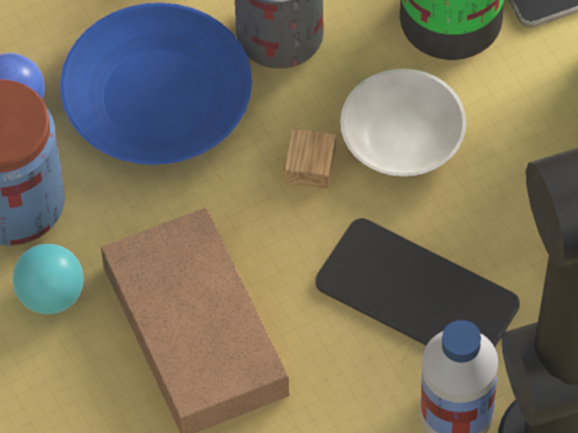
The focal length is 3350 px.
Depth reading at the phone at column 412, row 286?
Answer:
Approximately 2.71 m
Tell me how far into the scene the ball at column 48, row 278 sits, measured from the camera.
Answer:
Approximately 2.67 m
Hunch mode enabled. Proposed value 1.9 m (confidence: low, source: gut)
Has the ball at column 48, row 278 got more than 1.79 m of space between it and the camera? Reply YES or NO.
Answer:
YES
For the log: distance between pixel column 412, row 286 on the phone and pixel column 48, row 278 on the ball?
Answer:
Approximately 0.29 m
